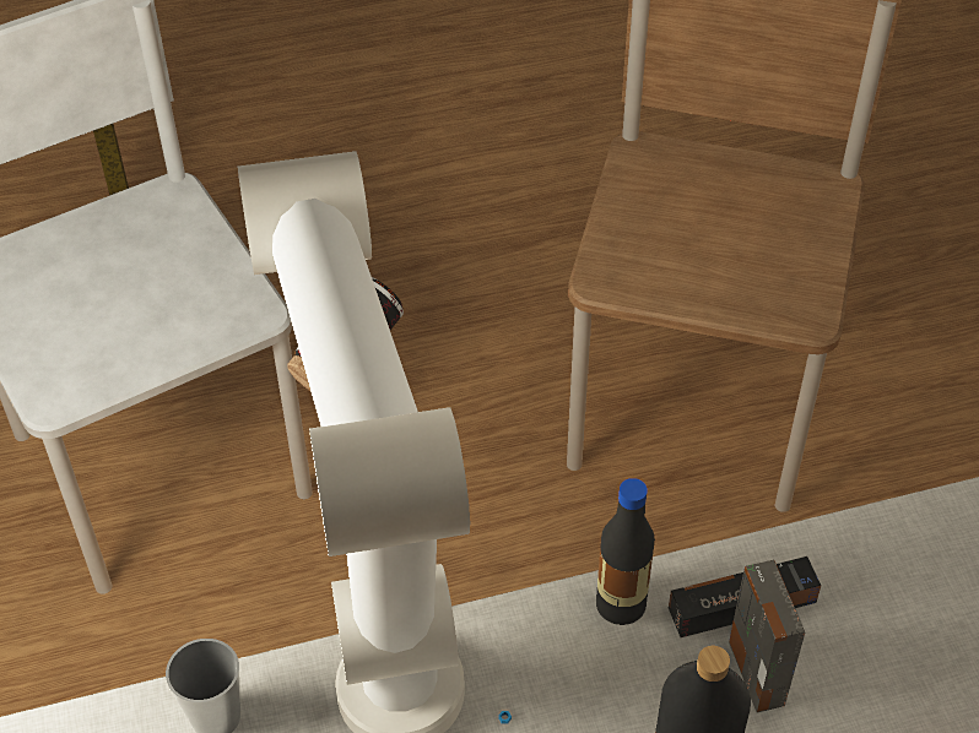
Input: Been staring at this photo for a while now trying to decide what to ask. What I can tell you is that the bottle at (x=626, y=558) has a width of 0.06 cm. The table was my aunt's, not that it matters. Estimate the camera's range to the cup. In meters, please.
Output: Around 1.85 m.
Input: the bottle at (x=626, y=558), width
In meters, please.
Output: I think there's been a mix-up: it looks like 0.06 m, not 0.06 cm.
